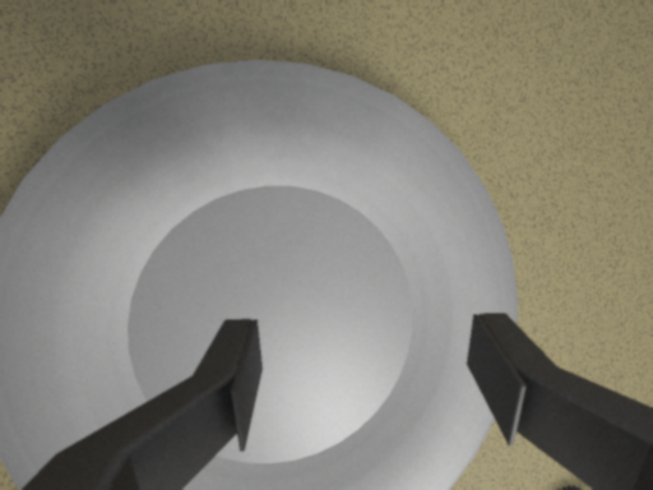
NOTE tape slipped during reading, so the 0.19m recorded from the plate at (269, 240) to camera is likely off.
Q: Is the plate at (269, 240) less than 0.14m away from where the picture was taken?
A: No
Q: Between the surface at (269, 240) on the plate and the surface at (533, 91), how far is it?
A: 0.178m
